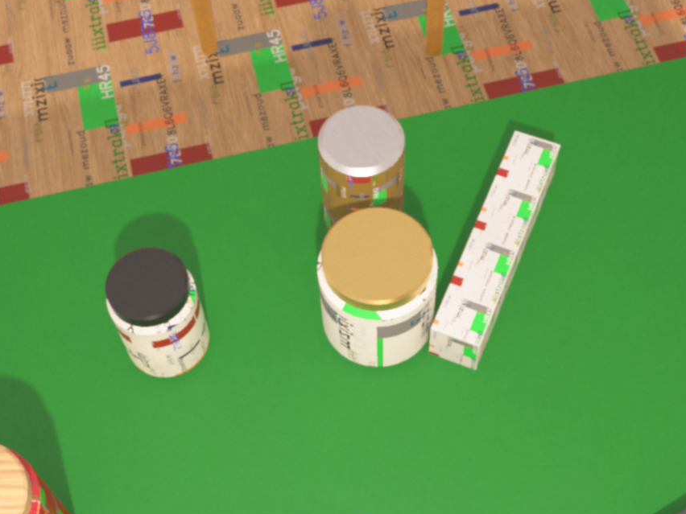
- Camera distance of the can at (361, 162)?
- 83.7 centimetres.
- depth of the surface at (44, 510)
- 73.5 centimetres.
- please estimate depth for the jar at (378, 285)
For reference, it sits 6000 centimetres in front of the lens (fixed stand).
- That 6000 centimetres doesn't fit this picture. I'd estimate 80.1 centimetres.
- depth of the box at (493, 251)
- 88.3 centimetres.
